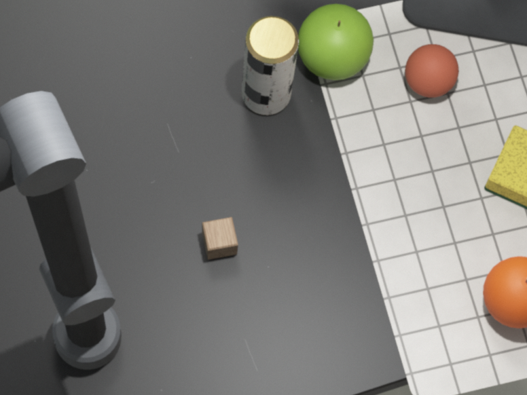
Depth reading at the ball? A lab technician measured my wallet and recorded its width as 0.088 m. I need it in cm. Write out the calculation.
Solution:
Physical span ≈ 5.5 cm
Opposite edges: (412, 89), (450, 51)
Apparent span = √((450 − 412)² + (89 − 51)²) = 54 px
Focal length ≈ 1610 px
Distance = focal length × physical span ÷ apparent span = 1610 × 5.5 ÷ 54 = 164.0 cm
